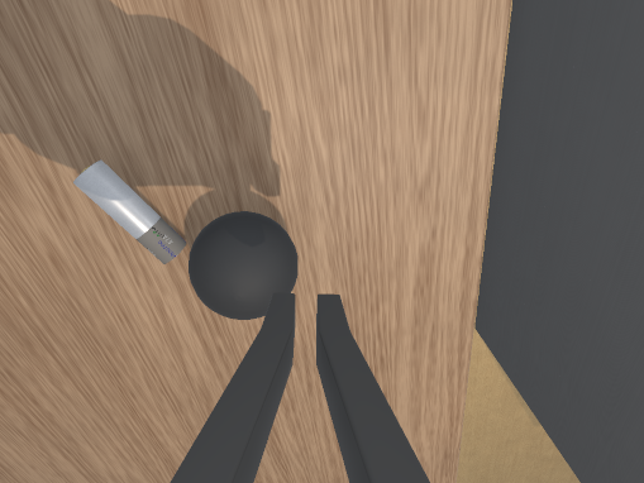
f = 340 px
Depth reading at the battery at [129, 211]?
8 inches
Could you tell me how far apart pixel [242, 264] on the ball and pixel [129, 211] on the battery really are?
3 inches
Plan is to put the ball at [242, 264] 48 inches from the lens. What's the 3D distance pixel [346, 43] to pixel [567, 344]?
31 inches
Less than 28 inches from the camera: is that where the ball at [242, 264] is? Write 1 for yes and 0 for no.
1
